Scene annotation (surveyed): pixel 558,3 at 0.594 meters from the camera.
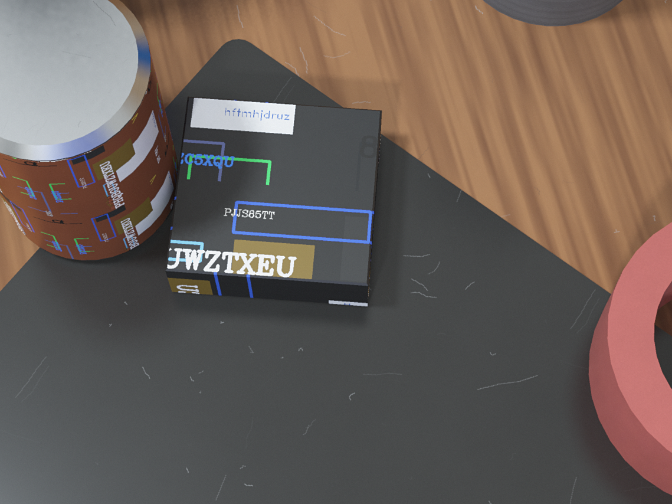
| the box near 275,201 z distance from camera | 0.558 meters |
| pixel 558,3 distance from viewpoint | 0.594 meters |
